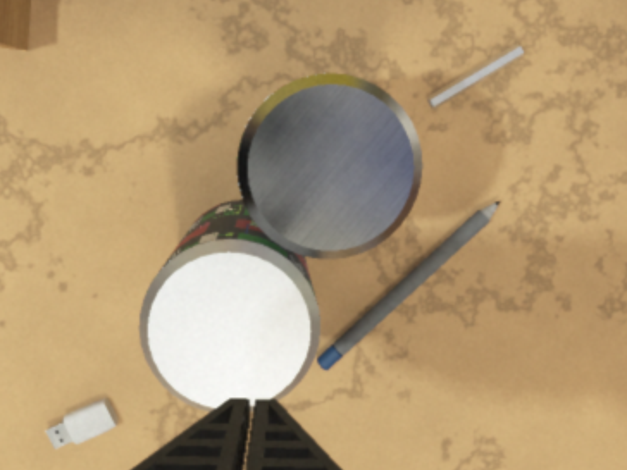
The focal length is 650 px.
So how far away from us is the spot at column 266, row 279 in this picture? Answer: Roughly 230 mm from the viewpoint.
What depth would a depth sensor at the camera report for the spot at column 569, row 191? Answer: Looks like 359 mm.
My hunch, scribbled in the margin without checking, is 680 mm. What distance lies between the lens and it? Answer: Roughly 359 mm from the viewpoint.
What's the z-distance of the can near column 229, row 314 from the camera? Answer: About 232 mm from the camera.
